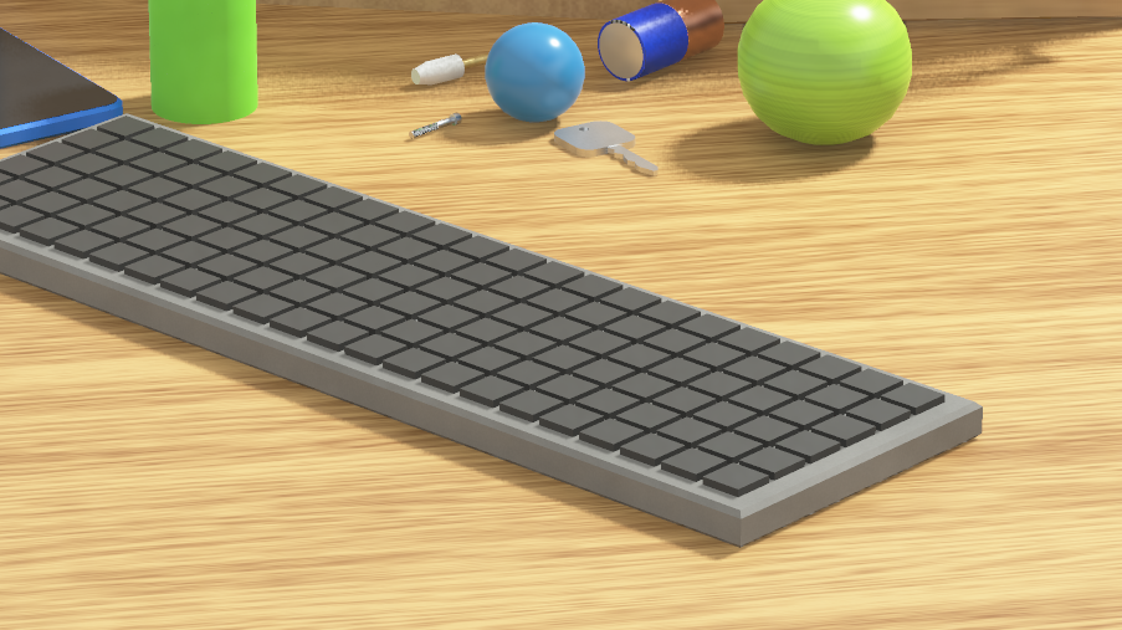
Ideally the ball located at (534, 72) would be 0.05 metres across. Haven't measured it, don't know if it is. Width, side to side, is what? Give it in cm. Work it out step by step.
Distance from the camera ≈ 254.1 cm
Edge pixels: (500, 107), (569, 38)
Size in pixels = sqrt((569 - 500)^2 + (107 - 38)^2) = 98 px
Focal length ≈ 6390 px
Physical size = distance from the camera * size in pixels / focal length = 254.1 * 98 / 6390 = 3.9 cm
